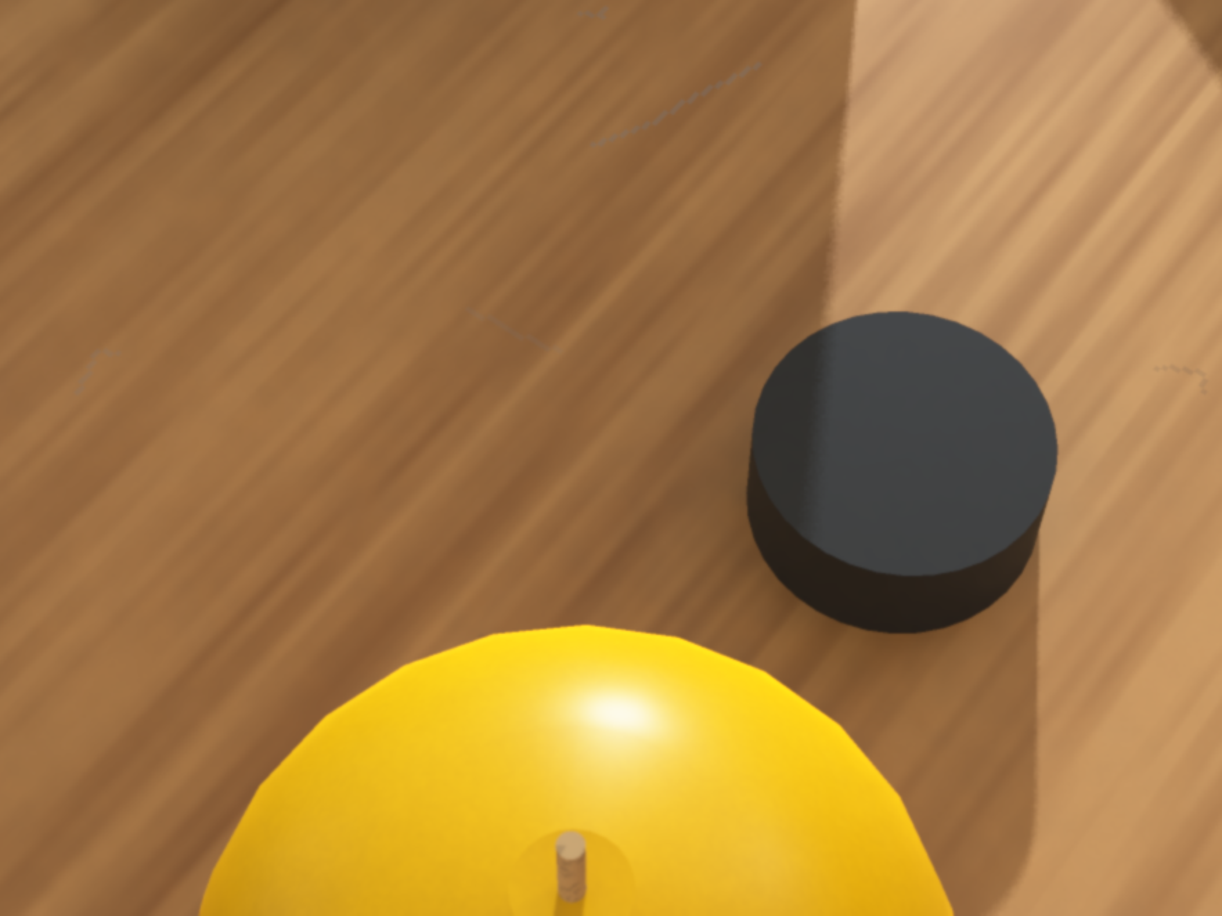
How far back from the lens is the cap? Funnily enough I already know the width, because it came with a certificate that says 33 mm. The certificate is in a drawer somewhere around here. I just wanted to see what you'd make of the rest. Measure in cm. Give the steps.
Physical size ≈ 3.3 cm, as given
Endpoints: (753, 429), (1043, 514)
Size in pixels = √((1043 - 753)² + (514 - 429)²) = 302 px
Focal length ≈ 2560 px
Distance from the camera = focal length · physical size / size in pixels = 2560 · 3.3 / 302 = 28.0 cm
